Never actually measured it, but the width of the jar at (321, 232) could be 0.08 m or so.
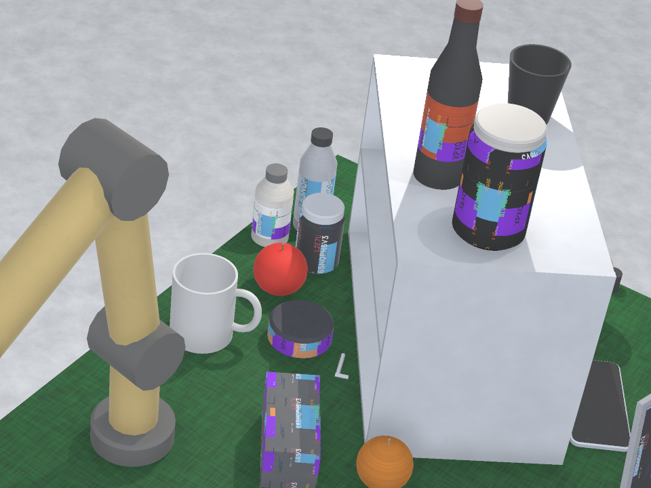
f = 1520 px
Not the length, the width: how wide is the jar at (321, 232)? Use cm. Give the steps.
Distance from the camera ≈ 207.4 cm
Opposite edges: (297, 230), (342, 236)
Size in pixels = √((342 − 297)² + (236 − 230)²) = 45 px
Physical size = distance from the camera × size in pixels / focal length = 207.4 × 45 / 1520 = 6.1 cm
